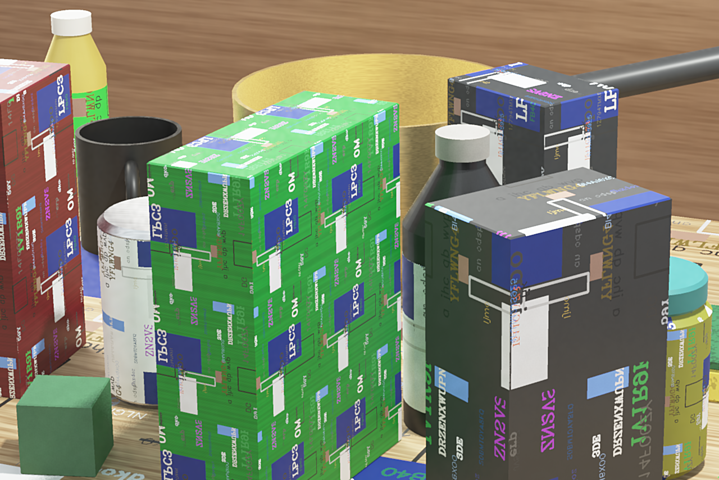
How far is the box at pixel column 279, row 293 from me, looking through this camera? 1079 millimetres.
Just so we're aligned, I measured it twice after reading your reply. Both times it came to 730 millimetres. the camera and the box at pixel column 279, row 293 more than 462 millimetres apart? Yes.
